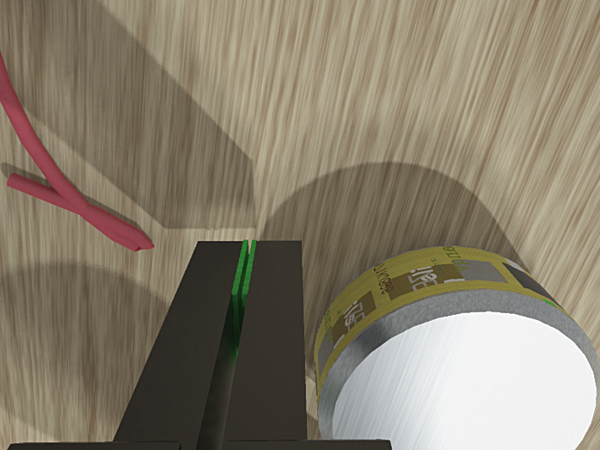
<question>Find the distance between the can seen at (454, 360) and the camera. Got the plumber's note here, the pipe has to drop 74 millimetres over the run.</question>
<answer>123 millimetres</answer>
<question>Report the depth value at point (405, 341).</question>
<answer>120 millimetres</answer>
